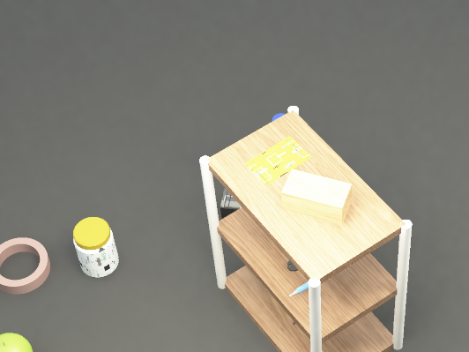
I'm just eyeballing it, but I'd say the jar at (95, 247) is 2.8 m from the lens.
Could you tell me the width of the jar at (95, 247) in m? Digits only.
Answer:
0.07
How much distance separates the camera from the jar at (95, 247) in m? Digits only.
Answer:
2.07
